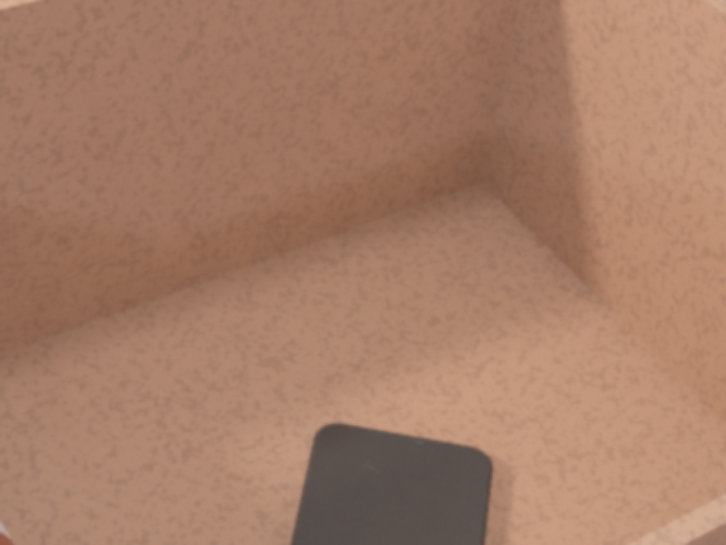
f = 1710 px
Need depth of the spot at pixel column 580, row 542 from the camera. Roughly 662 mm
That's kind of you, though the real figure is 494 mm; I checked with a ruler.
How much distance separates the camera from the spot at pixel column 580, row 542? 494 mm
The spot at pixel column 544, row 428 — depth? Roughly 525 mm
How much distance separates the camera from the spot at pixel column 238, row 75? Roughly 504 mm
